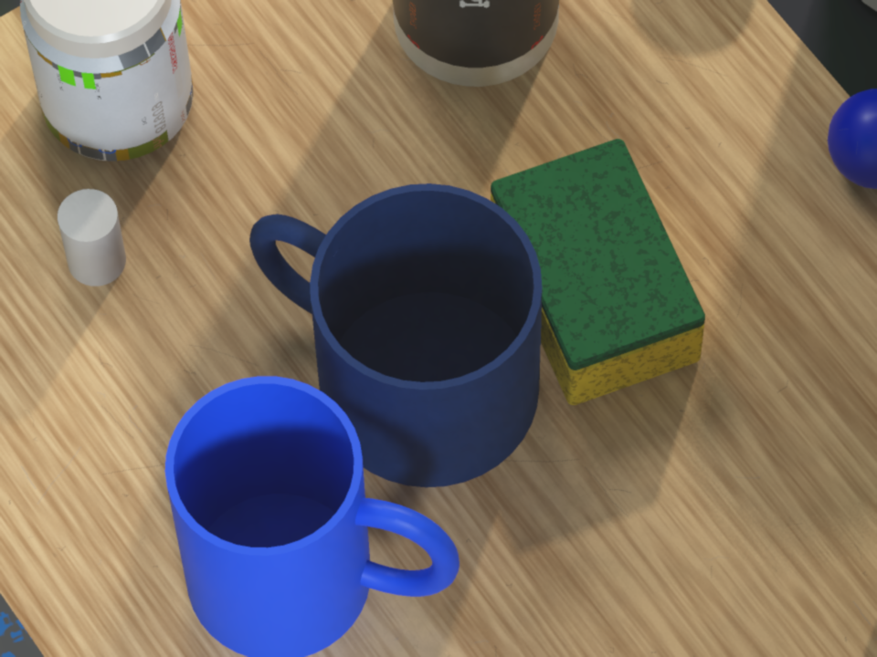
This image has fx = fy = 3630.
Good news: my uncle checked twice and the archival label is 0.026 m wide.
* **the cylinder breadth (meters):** 0.02
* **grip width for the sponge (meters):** 0.05
